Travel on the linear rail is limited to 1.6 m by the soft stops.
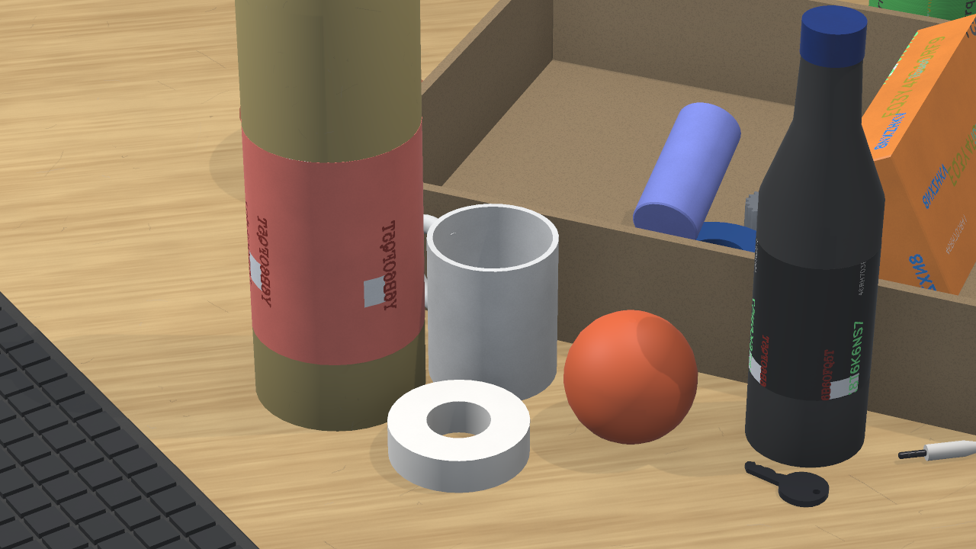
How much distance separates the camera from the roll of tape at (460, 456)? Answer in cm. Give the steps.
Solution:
Real size ≈ 6.9 cm
Endpoints: (387, 436), (529, 436)
Size in pixels = 529 - 387 = 142 px
Focal length ≈ 2770 px
Depth = focal length · real size / size in pixels = 2770 · 6.9 / 142 = 134.6 cm
